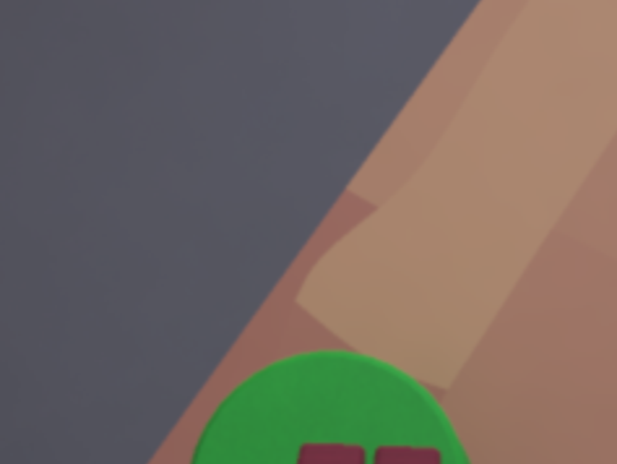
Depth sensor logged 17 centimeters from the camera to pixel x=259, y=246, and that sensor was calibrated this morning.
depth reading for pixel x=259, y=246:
17 centimeters
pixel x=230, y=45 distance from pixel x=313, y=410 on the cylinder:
7 centimeters
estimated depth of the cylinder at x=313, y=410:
13 centimeters
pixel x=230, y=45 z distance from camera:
18 centimeters
